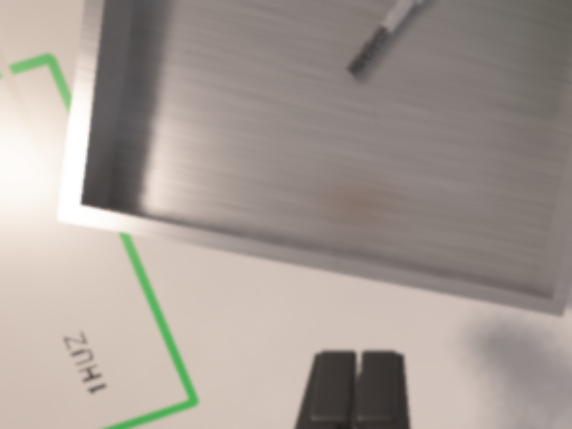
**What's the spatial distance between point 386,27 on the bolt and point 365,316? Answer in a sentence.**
As the crow flies, point 386,27 on the bolt to point 365,316 is 3.9 inches.

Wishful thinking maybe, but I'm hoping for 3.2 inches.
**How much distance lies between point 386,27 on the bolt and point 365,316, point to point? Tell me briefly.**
Straight-line distance, point 386,27 on the bolt to point 365,316: 3.9 inches.

